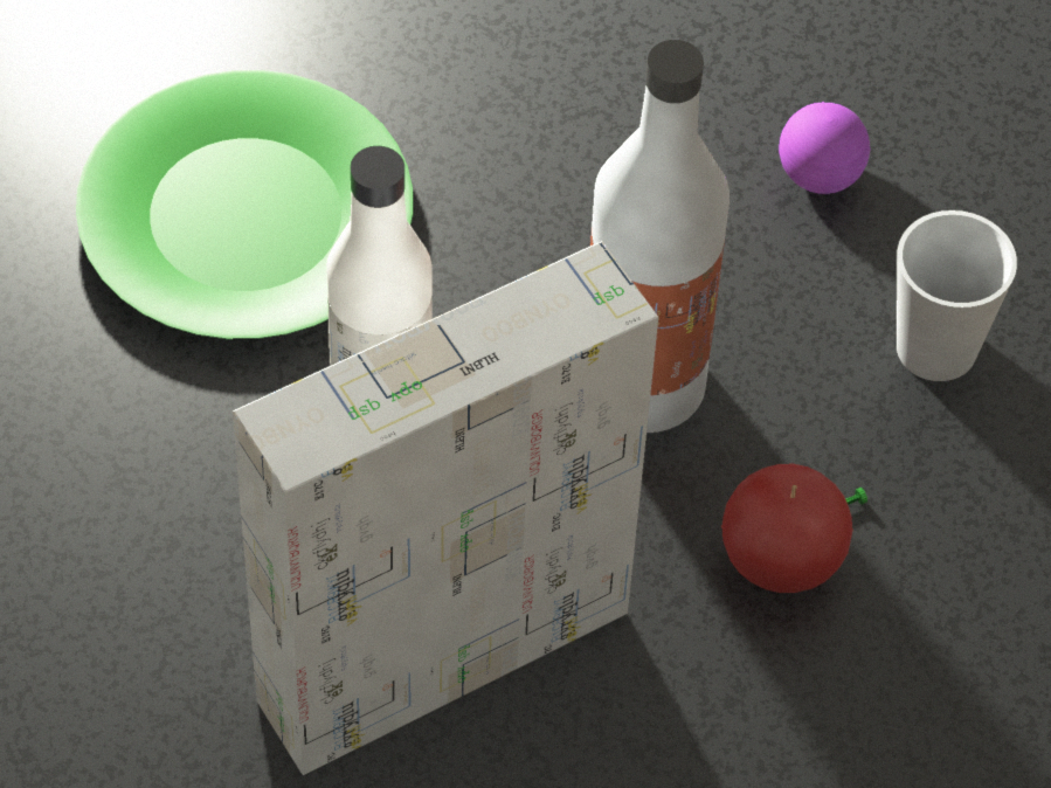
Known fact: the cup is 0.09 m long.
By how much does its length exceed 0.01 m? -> That would be 0.08 m.
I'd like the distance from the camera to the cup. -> 1.79 m.
